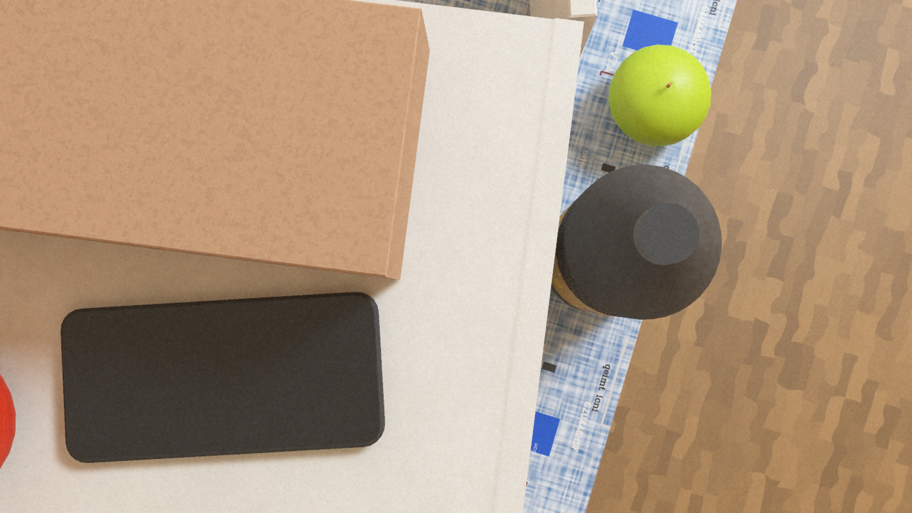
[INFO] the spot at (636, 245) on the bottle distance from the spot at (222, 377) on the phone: 215 mm.
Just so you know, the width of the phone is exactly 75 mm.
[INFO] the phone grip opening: 75 mm.
